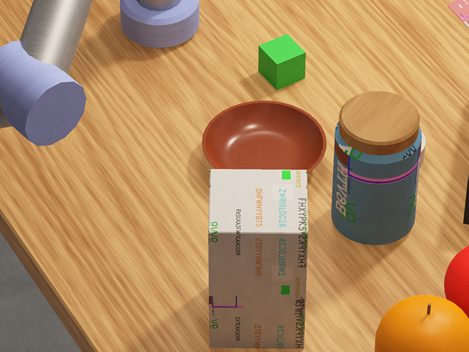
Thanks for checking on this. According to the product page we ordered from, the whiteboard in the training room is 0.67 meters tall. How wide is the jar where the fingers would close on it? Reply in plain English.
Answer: Width-wise, the jar comes in at 0.07 meters.
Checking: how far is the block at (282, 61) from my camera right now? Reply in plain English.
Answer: The camera sees the block at (282, 61) at a depth of 1.9 meters.
